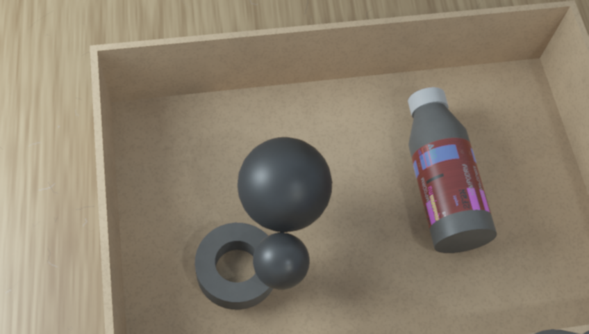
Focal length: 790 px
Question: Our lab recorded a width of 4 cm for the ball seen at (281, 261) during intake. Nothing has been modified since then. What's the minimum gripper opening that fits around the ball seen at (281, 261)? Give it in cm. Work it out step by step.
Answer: Real span = 4.0 cm (given)
No estimate is needed, so the answer is 4.0 cm.
